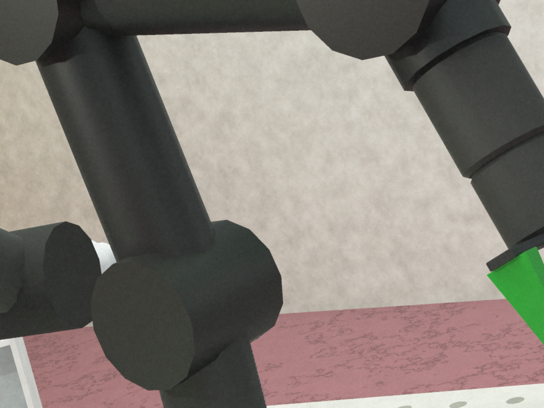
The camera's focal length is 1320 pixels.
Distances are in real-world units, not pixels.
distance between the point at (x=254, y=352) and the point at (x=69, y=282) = 294.6 centimetres.
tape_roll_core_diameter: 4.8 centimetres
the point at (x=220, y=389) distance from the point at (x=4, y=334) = 41.5 centimetres.
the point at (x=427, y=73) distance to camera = 80.8 centimetres.
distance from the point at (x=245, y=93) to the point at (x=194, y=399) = 353.1 centimetres.
